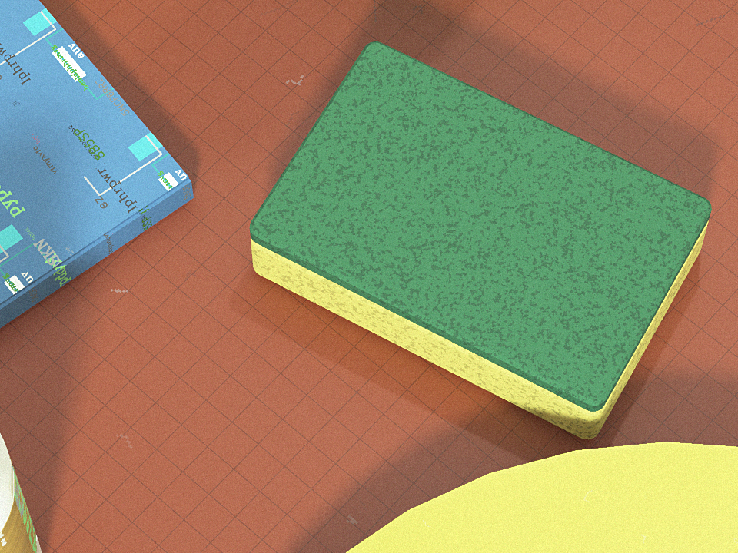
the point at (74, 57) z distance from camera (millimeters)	694
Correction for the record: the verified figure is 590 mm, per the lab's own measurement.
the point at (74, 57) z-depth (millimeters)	590
